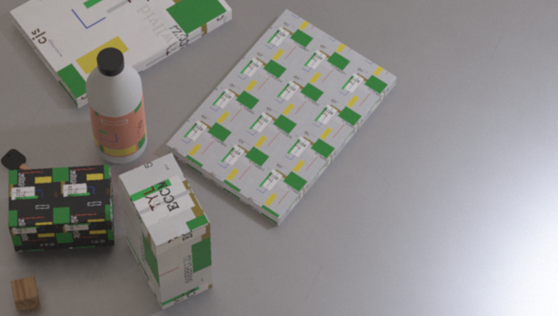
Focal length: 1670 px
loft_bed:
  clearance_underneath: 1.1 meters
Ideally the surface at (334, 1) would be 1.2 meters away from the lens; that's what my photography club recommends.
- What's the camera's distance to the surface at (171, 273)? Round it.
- The distance between the lens and the surface at (171, 273) is 1.8 meters.
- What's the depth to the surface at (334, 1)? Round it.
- In camera coordinates, the surface at (334, 1) has a depth of 2.1 meters.
